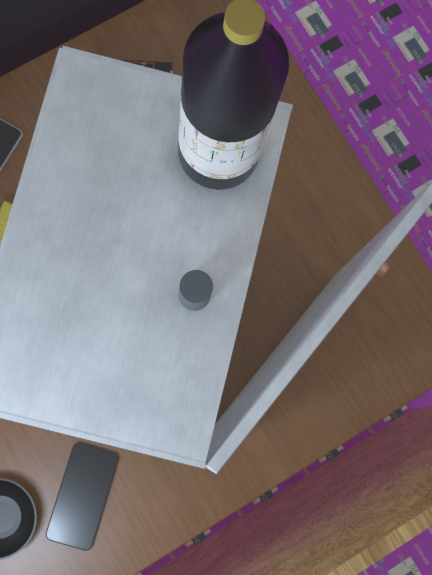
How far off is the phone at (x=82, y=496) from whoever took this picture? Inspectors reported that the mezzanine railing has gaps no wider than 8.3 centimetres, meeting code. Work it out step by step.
Physical size ≈ 15.9 cm
Endpoints: (67, 545), (96, 448)
Apparent size = √((96 − 67)² + (545 − 448)²) = 101 px
Focal length ≈ 900 px
Distance = focal length × physical size / apparent size = 900 × 15.9 / 101 = 141.7 cm
